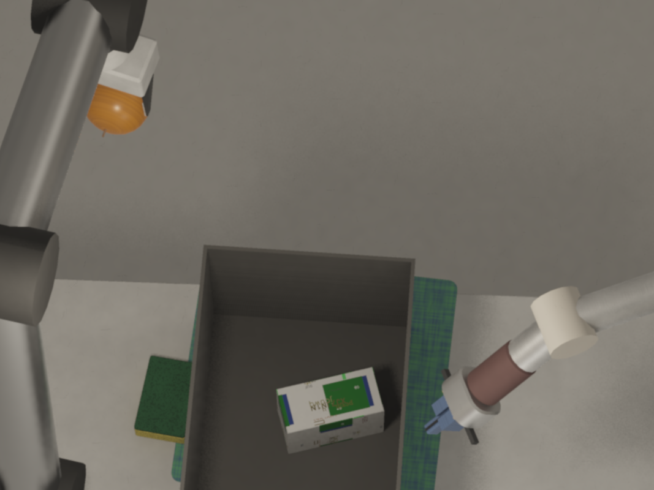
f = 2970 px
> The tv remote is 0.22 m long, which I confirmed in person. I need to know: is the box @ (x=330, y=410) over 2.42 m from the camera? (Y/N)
Y
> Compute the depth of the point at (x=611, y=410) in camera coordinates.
~3.79 m
